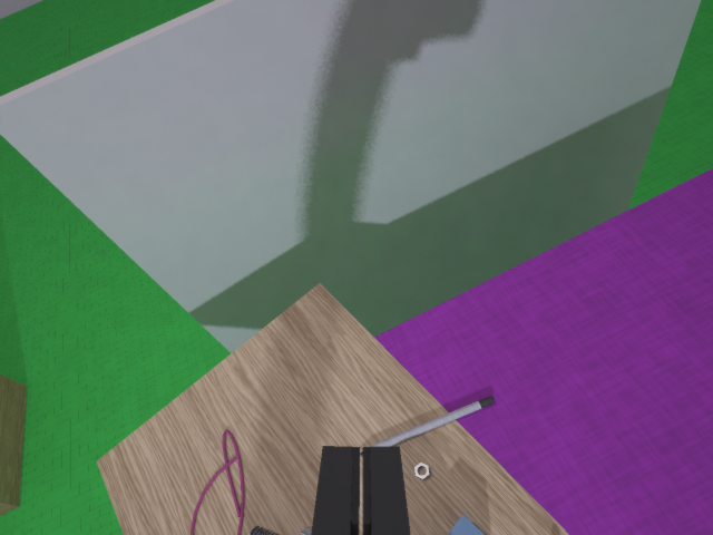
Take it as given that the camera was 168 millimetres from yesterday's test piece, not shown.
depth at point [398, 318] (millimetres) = 1084
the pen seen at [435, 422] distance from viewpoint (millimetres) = 455
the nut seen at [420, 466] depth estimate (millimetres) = 437
